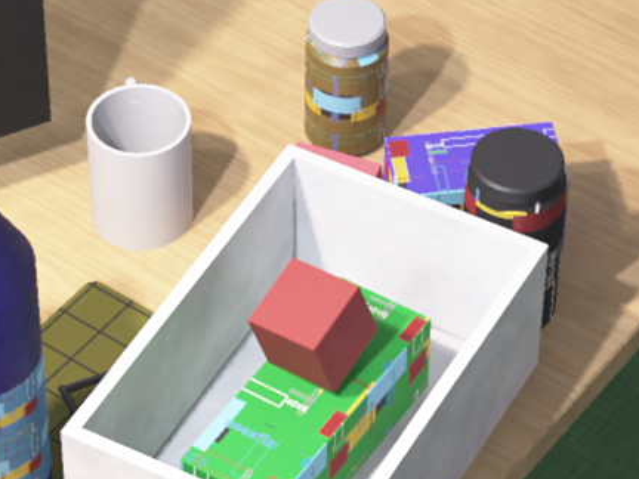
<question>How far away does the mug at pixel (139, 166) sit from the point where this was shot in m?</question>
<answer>In camera coordinates, the mug at pixel (139, 166) has a depth of 2.3 m.</answer>
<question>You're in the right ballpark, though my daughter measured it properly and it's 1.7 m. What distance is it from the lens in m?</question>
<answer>The camera sees the mug at pixel (139, 166) at a depth of 1.7 m.</answer>
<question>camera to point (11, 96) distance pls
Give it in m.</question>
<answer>Along the camera's viewing axis, point (11, 96) is 1.7 m out.</answer>
